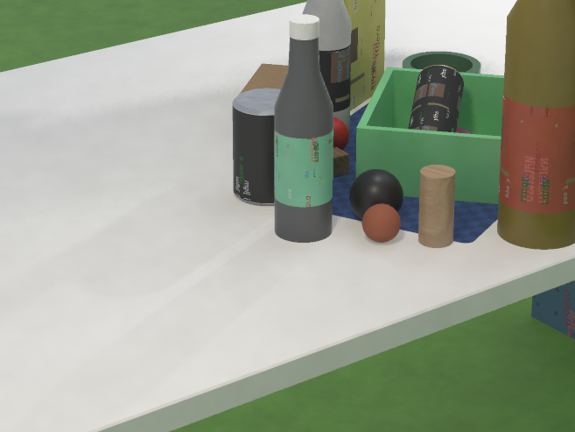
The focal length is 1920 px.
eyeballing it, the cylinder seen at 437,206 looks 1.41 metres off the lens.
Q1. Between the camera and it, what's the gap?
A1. 1.94 metres

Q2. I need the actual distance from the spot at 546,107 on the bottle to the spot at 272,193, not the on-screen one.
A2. 0.32 metres

